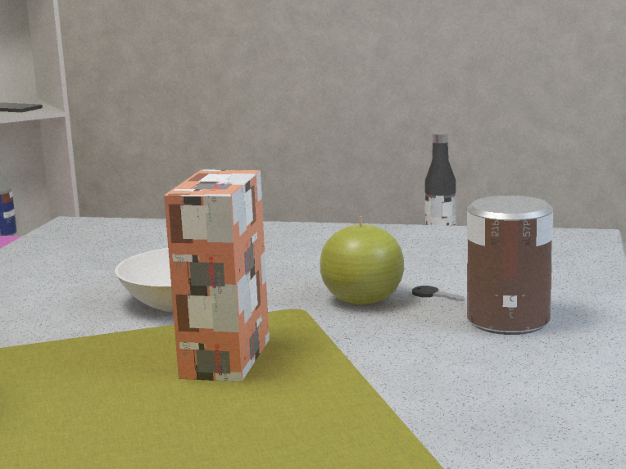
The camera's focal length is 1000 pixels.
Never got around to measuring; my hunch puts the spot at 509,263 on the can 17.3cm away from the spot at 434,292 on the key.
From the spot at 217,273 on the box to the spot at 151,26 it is 261.7cm.
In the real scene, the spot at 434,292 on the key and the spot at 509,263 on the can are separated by 13.9cm, point to point.
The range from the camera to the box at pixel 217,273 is 78.5cm.
